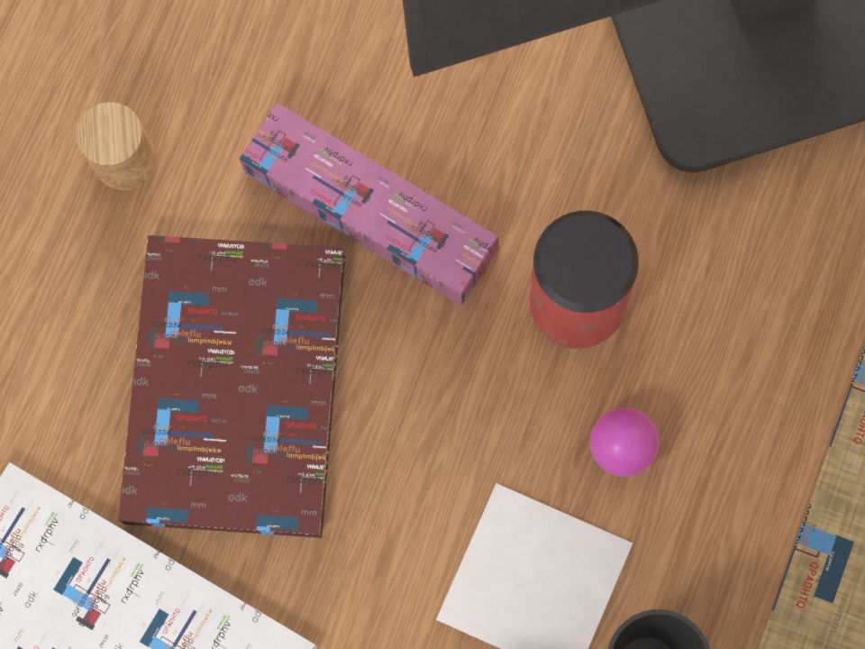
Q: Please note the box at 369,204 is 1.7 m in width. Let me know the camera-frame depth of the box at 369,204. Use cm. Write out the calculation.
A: 1.7 m can't be right, so I'll go by the picture.
True span ~ 5.3 cm
Opposite edges: (348, 236), (389, 170)
Span in the image = sqrt((389 - 348)**2 + (236 - 170)**2) = 78 px
Focal length ~ 1950 px
Depth = focal length * true span / span in the image = 1950 * 5.3 / 78 = 132.5 cm
